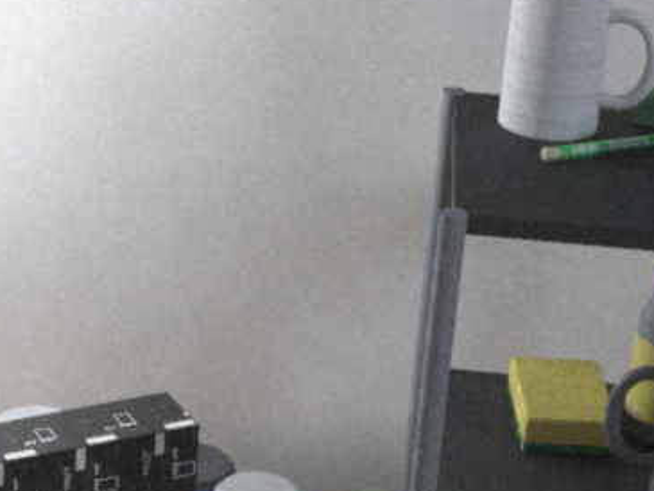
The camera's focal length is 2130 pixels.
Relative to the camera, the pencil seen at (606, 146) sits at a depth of 1.4 m.
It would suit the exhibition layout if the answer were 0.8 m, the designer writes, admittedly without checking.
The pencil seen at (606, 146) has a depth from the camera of 1.4 m.
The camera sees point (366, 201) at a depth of 1.8 m.
